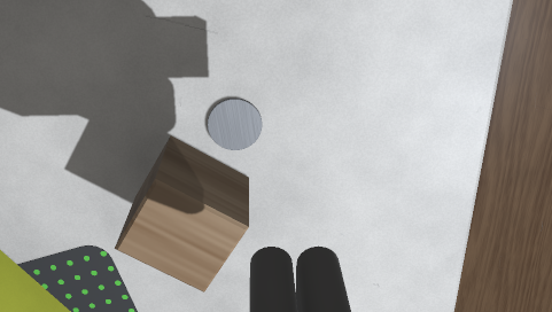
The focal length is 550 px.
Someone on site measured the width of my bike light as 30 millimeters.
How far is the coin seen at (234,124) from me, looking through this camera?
The depth is 223 millimeters.
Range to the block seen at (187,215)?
192 millimeters from the camera.
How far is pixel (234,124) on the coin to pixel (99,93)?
Around 56 millimeters.
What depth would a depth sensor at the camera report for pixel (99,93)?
218 millimeters or so.
